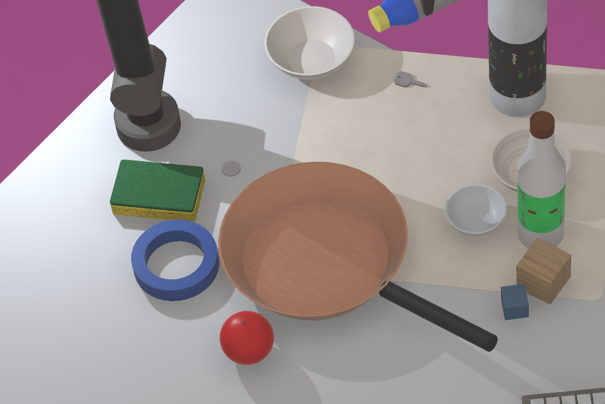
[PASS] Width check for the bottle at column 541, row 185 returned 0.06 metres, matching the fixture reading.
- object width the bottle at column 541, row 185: 0.06 metres
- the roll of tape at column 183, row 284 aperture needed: 0.11 metres
